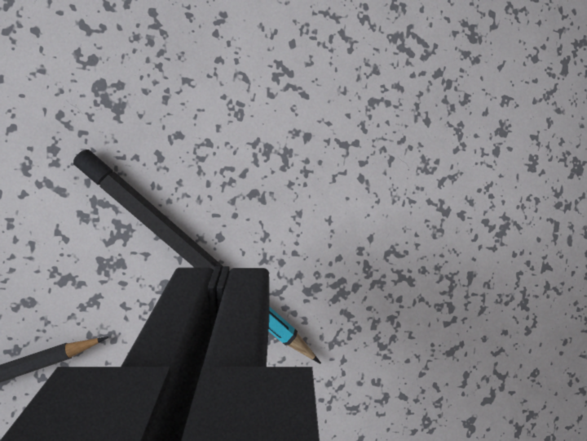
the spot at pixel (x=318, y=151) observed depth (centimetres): 20
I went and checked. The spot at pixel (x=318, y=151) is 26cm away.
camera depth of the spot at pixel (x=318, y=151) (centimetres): 26
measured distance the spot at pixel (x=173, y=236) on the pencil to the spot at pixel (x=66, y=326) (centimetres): 8
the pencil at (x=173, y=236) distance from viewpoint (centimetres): 24
